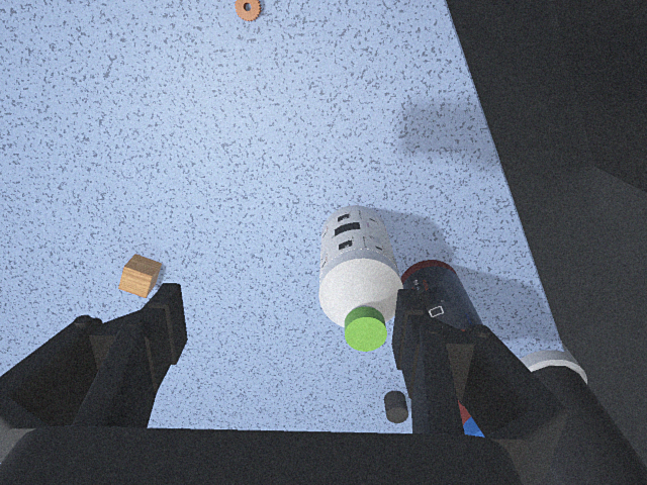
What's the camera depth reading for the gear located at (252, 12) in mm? About 357 mm from the camera.
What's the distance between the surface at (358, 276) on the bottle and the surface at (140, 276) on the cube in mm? approx 245 mm
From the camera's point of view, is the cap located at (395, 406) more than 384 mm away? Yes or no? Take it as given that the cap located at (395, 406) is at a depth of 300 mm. no
